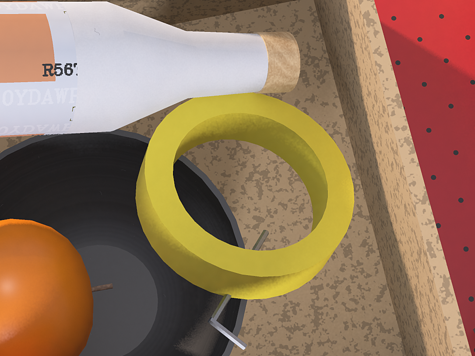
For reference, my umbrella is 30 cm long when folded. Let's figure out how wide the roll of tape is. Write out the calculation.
Depth ~ 55.4 cm
Edge pixels: (152, 135), (332, 253)
Size in pixels = sqrt((332 - 152)**2 + (253 - 135)**2) = 215 px
Focal length ~ 1180 px
Physical size = depth * size in pixels / focal length = 55.4 * 215 / 1180 = 10.1 cm
